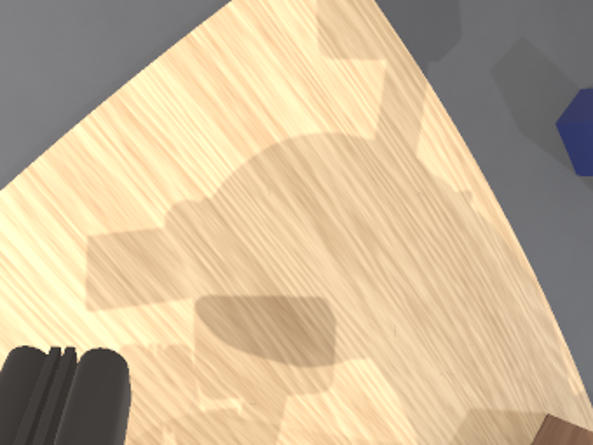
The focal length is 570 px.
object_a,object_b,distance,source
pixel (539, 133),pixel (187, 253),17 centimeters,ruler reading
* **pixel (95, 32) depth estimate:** 15.1 centimeters
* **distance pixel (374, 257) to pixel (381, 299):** 1.6 centimeters
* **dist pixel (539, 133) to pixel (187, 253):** 17 centimeters
